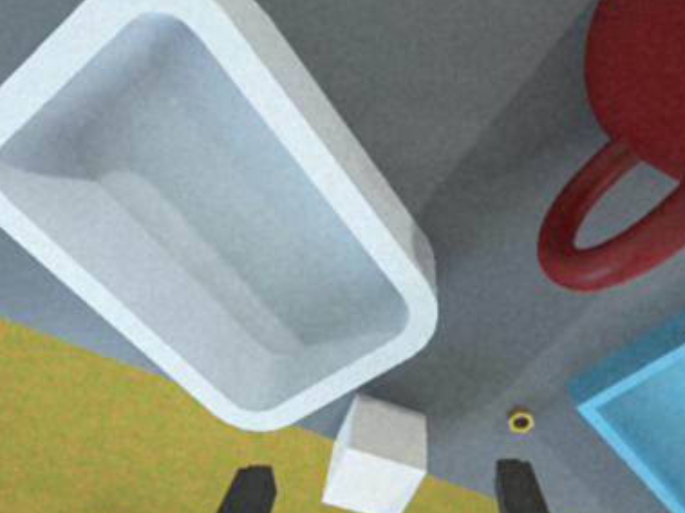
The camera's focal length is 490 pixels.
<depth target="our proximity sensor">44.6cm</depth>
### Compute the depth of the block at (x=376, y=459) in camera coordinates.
~16.8cm

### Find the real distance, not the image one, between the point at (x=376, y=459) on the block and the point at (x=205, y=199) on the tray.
~10.6cm

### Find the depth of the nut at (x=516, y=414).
~18.2cm

